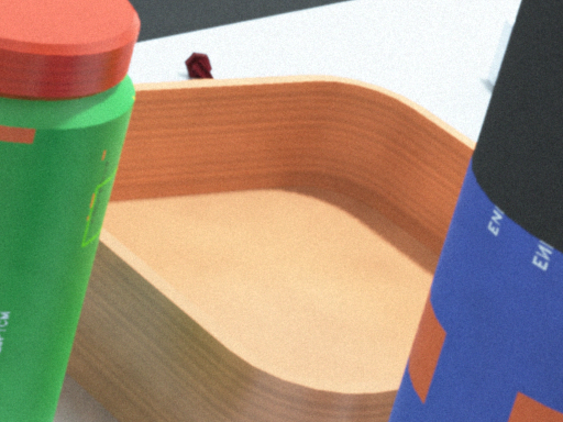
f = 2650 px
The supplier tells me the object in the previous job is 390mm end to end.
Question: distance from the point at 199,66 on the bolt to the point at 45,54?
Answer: approximately 378mm

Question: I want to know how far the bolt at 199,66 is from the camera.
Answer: approximately 1000mm

